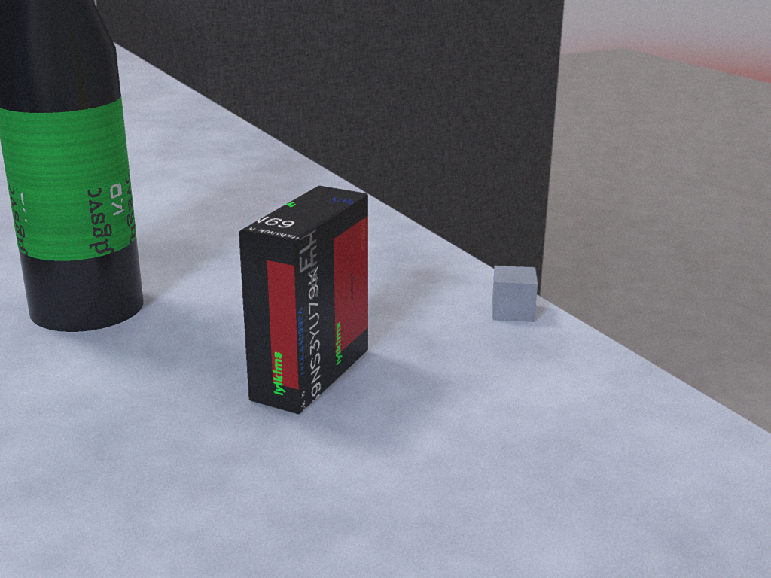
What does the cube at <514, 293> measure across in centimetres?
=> 2.3cm
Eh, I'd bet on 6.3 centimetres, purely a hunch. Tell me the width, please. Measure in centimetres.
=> 2.3cm
